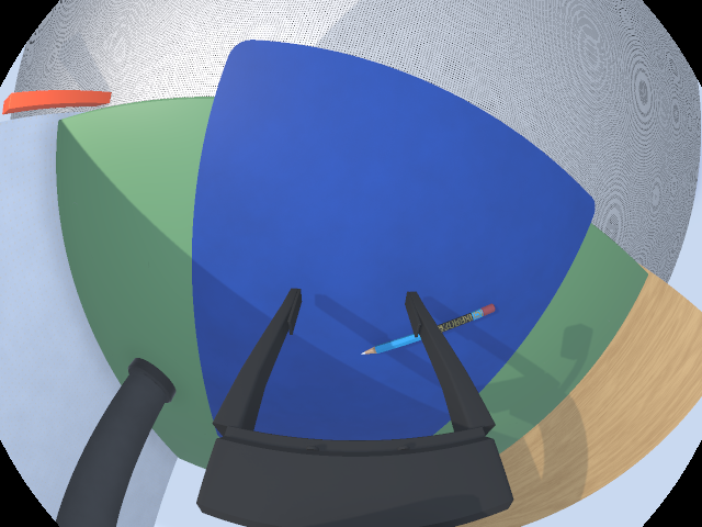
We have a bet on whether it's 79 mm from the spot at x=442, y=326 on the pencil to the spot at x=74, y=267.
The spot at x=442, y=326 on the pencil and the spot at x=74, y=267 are 495 mm apart.
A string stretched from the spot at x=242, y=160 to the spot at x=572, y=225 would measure 302 mm.
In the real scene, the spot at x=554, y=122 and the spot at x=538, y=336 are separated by 1254 mm, point to point.
